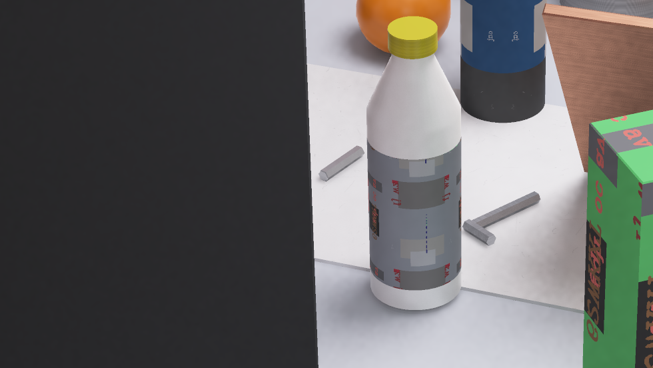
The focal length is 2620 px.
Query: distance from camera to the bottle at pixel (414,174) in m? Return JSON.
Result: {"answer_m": 1.59}
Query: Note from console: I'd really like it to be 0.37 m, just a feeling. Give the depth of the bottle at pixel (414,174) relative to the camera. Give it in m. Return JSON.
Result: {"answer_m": 1.59}
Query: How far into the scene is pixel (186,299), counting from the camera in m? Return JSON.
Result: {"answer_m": 1.36}
